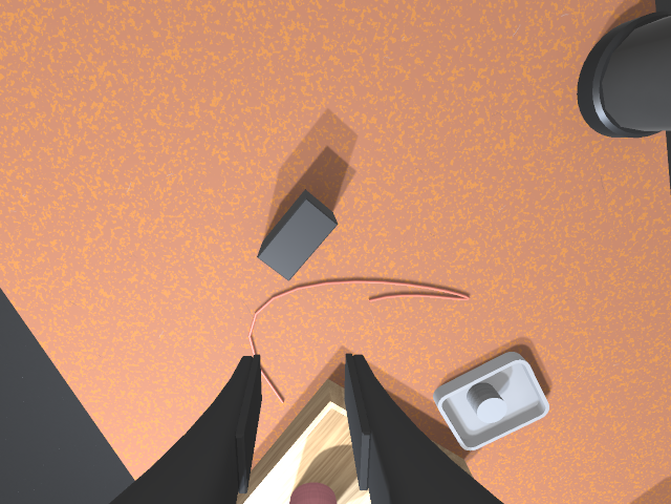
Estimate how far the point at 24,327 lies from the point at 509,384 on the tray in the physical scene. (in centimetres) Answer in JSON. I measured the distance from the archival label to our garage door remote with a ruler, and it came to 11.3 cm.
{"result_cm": 150.2}

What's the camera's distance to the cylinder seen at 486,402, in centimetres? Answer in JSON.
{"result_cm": 37.2}

